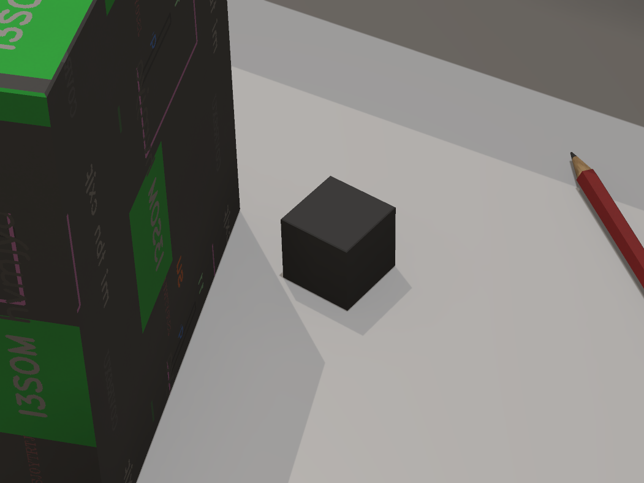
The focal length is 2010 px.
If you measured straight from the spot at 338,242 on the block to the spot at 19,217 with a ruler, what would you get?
19.1 cm

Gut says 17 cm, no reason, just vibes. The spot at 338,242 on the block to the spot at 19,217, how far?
19.1 cm

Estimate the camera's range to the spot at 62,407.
64.4 cm

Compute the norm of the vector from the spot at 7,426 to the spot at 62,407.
2.4 cm

